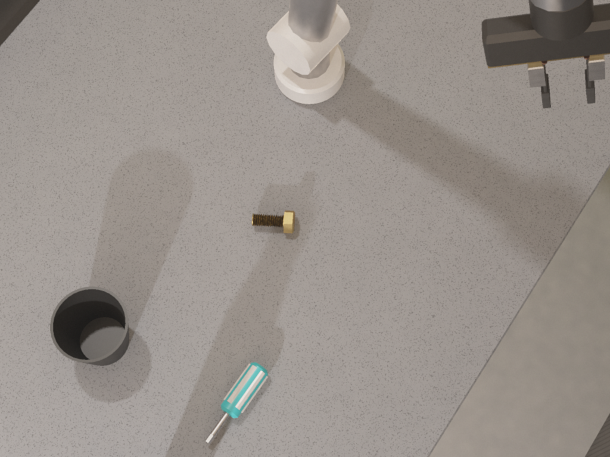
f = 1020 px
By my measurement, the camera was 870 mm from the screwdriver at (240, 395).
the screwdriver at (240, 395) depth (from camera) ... 870 mm.
